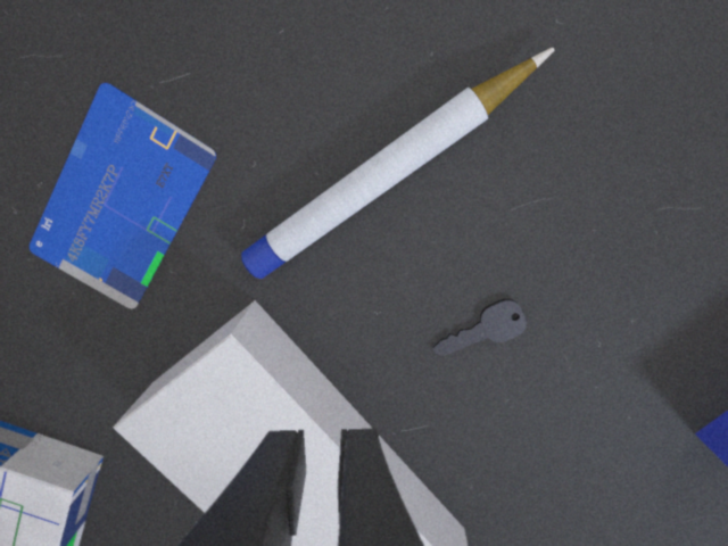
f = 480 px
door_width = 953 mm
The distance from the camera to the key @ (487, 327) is 221 mm.
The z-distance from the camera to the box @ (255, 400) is 195 mm.
